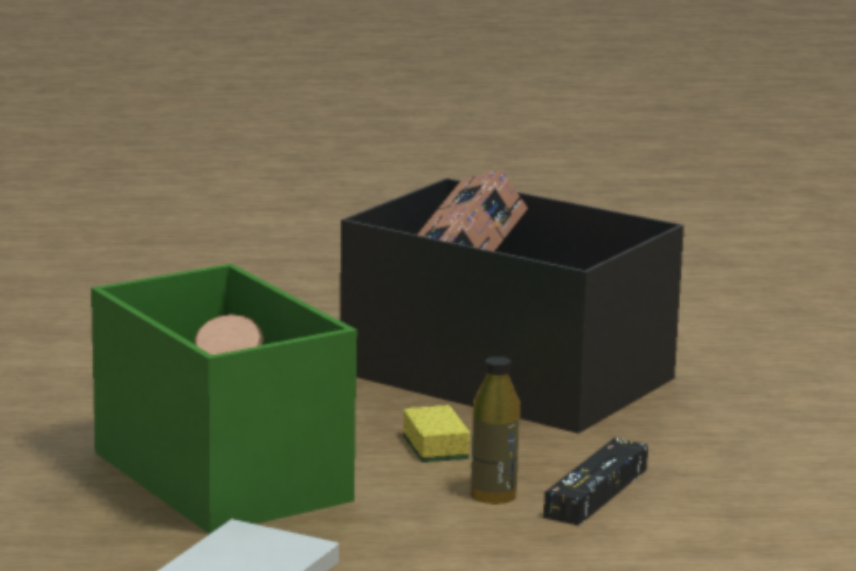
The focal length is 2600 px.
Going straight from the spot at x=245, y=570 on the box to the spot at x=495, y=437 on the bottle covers 0.39 m.
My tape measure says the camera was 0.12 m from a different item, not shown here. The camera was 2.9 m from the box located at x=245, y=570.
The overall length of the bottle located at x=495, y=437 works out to 0.18 m.
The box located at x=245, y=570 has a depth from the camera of 2.9 m.
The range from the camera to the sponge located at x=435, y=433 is 3.26 m.
